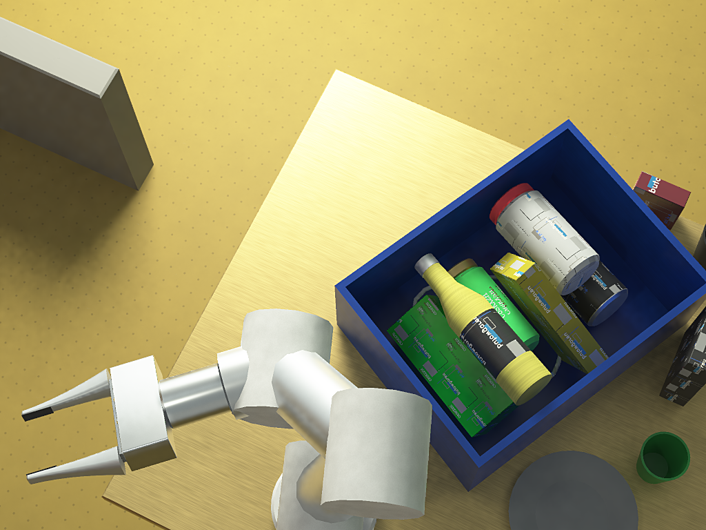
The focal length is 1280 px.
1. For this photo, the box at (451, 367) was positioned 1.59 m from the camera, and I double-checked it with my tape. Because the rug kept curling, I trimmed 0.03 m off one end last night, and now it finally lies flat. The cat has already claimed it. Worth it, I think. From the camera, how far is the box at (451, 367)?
It's 1.59 m away.
